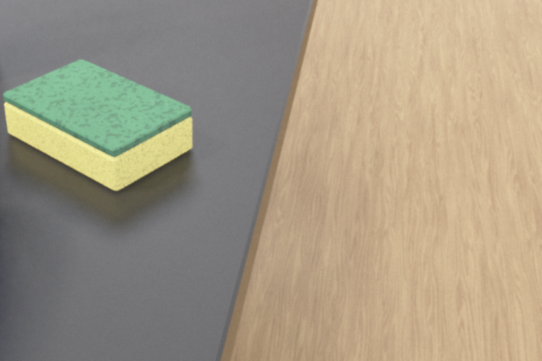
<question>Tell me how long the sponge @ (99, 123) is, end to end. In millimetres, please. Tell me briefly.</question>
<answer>Along its longest axis, the sponge @ (99, 123) measures 111 millimeters.</answer>
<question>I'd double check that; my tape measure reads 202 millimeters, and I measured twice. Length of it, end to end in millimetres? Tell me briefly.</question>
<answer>The true length of the sponge @ (99, 123), not its pixel size, is 202 millimeters.</answer>
